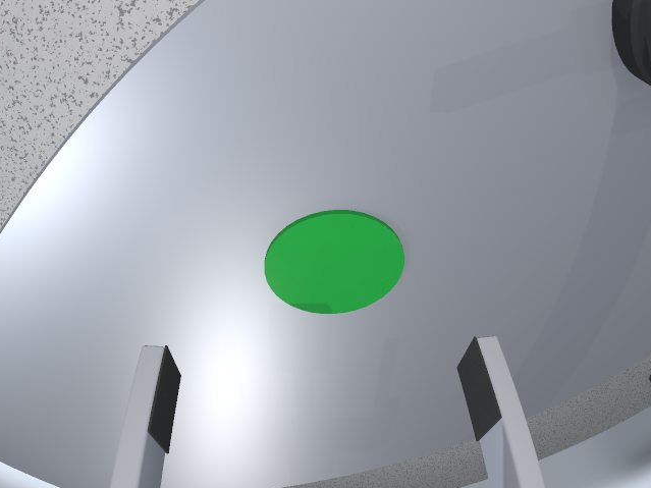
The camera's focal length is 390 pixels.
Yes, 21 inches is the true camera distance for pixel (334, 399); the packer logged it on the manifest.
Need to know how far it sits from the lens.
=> 21 inches from the camera.
